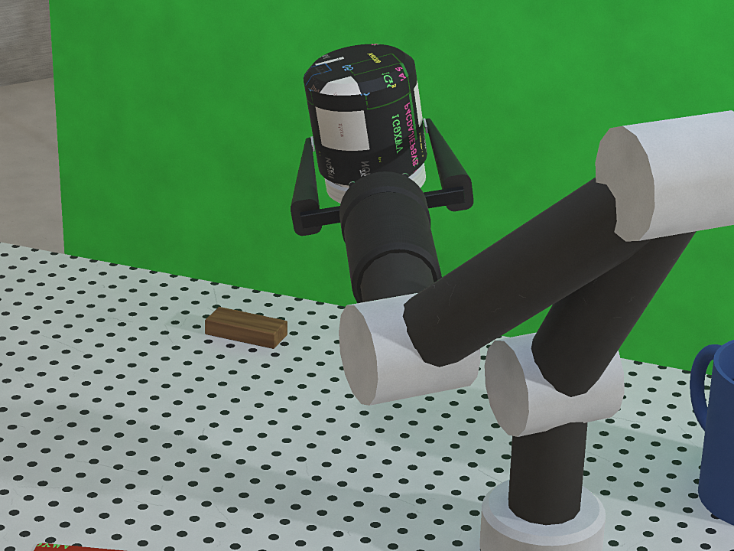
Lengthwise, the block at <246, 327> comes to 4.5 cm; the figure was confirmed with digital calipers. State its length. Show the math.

Real size = 4.5 cm (given)
So the length is 4.5 cm.
